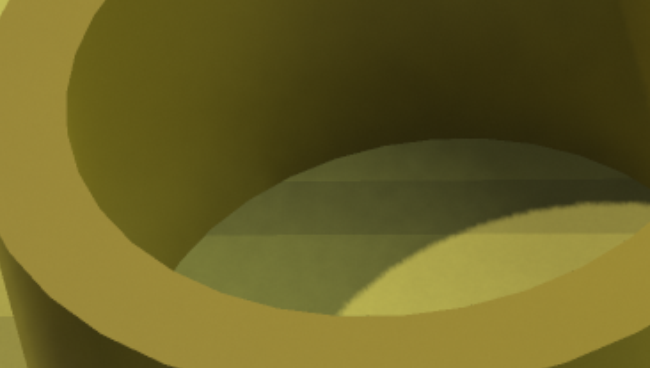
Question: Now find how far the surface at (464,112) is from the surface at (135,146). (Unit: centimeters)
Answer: 4.9 cm

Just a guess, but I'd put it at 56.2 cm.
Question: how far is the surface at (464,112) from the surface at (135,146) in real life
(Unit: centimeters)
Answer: 4.9 cm

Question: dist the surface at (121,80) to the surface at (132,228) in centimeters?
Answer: 2.1 cm

